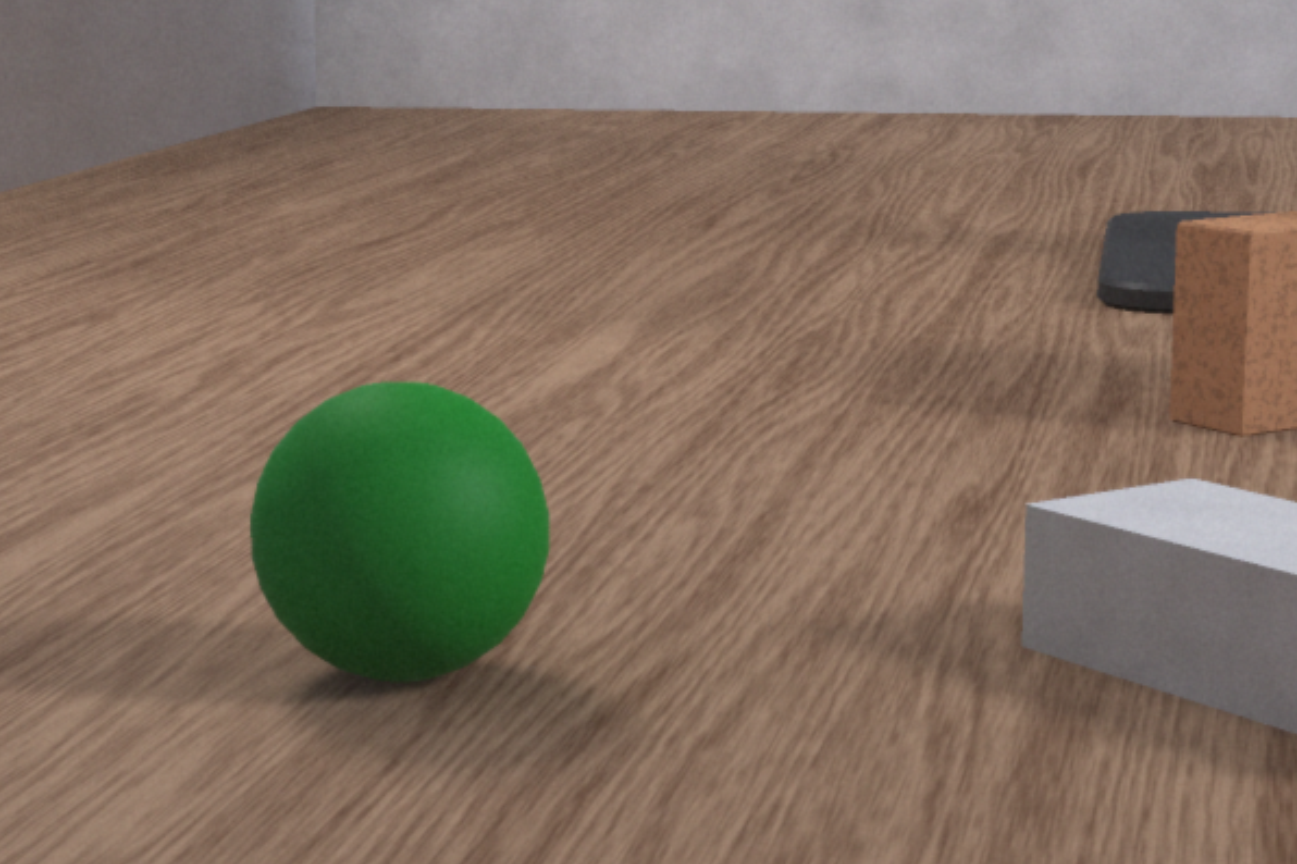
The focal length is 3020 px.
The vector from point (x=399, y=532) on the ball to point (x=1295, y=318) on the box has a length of 353 mm.
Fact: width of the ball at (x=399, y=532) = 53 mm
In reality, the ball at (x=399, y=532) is 53 mm wide.
